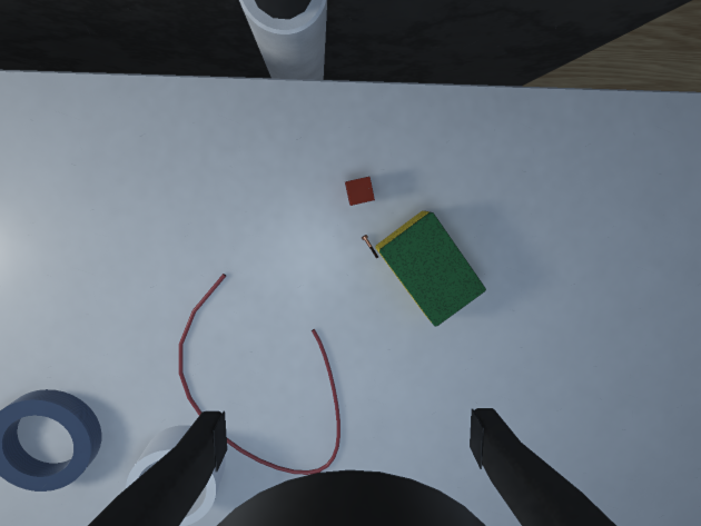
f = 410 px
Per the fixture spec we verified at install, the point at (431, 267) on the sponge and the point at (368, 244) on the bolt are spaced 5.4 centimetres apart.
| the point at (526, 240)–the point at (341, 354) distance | 18.7 centimetres |
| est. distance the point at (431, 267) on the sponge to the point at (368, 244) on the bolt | 5.4 centimetres |
